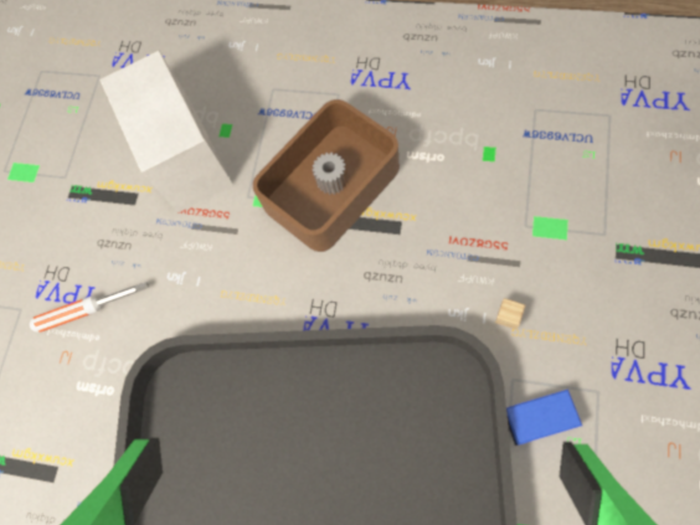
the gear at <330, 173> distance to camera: 47.8 cm
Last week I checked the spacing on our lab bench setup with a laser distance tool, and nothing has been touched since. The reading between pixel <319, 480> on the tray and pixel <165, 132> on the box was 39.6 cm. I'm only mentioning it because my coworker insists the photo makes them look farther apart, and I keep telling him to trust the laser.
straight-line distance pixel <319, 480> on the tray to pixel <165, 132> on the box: 39.6 cm
